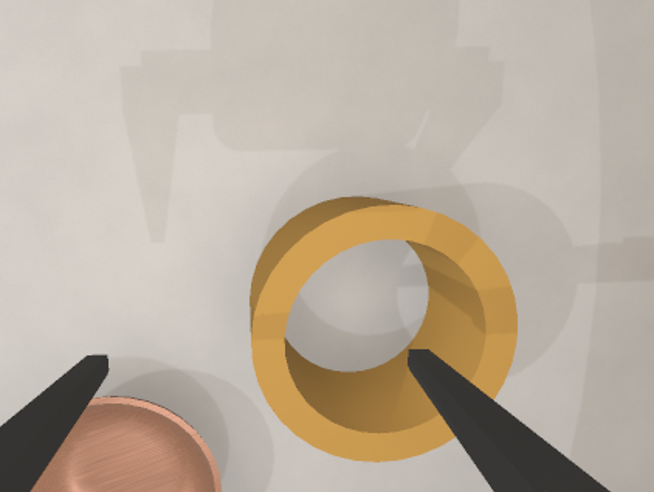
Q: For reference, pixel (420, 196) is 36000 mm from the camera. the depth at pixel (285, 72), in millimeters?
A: 176 mm
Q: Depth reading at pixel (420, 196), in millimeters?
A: It looks closer to 200 mm, so I'd double-check that 36000 mm.
